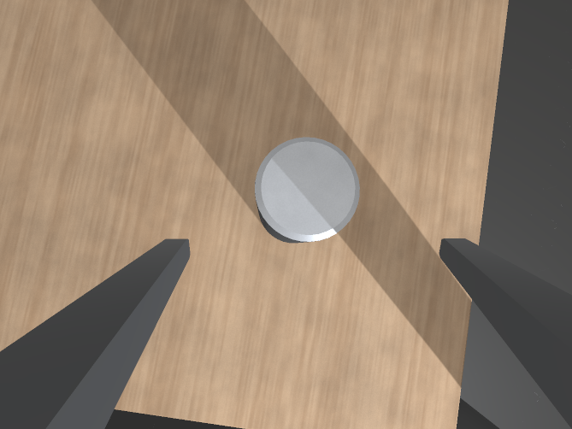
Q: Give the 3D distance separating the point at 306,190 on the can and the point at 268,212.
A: 2.6 cm
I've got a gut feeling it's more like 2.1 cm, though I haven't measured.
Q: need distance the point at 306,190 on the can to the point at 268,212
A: 2.6 cm
